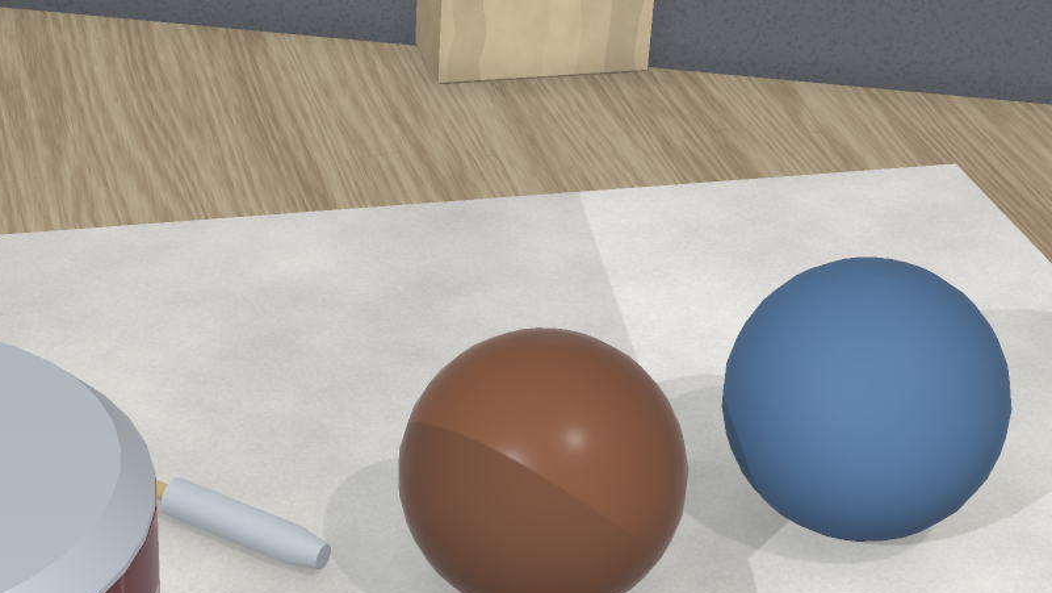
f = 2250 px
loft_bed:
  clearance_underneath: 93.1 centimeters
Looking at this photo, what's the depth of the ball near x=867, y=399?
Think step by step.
Actual size: about 5.4 cm
Edge pixels: (723, 399), (1010, 399)
Size in the image = 1010 - 723 = 287 px
Depth = focal length * actual size / size in the image = 2250 * 5.4 / 287 = 42.3 cm
